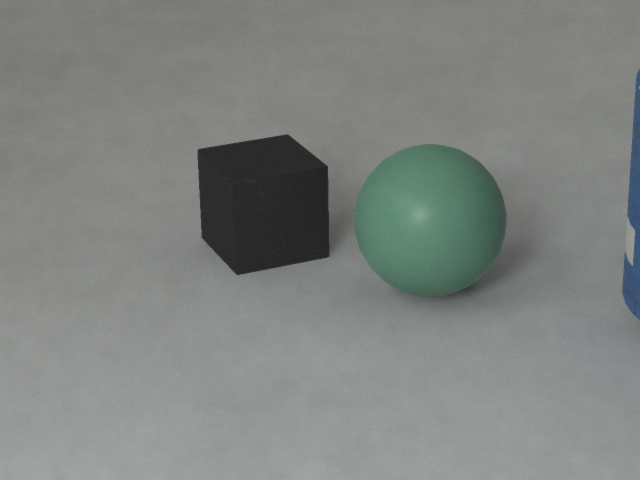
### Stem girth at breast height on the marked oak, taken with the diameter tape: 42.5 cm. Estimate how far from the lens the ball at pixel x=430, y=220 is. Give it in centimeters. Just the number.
49.7

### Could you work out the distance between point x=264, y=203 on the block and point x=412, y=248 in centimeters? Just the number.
6.2

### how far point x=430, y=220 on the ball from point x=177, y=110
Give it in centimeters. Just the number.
23

